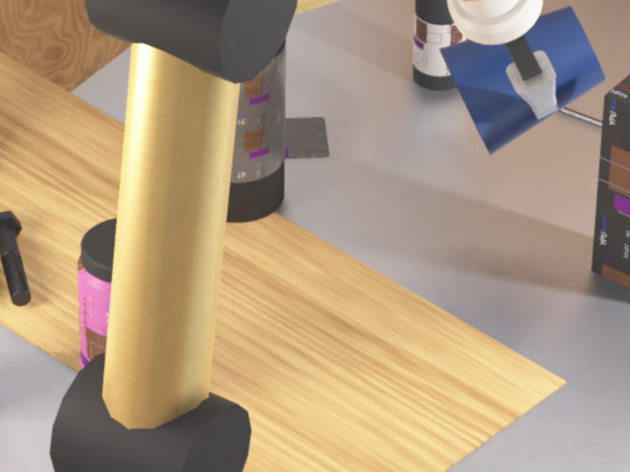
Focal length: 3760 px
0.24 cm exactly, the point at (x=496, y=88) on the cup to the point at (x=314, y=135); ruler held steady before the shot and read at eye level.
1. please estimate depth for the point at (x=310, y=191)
Around 2.99 m.
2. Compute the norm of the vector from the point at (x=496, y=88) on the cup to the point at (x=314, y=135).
I think there's been a mix-up: it looks like 0.24 m, not 0.24 cm.
